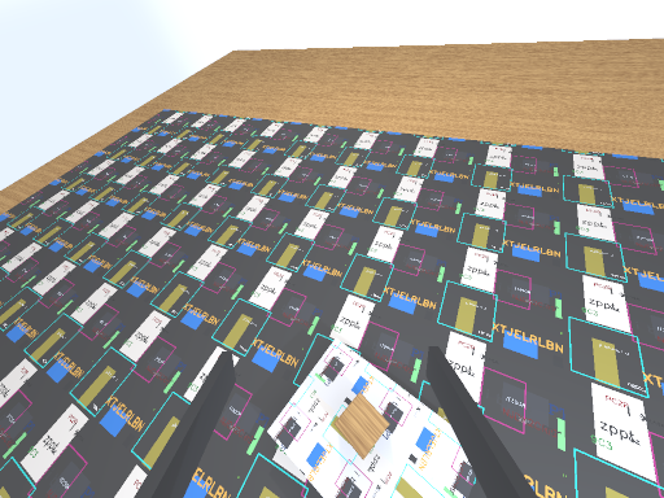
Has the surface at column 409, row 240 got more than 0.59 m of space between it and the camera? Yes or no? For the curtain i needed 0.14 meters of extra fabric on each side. No.
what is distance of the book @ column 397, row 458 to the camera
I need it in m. 0.288 m.
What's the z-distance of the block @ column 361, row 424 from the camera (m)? 0.276 m.
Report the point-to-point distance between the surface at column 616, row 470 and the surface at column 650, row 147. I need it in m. 2.598 m.
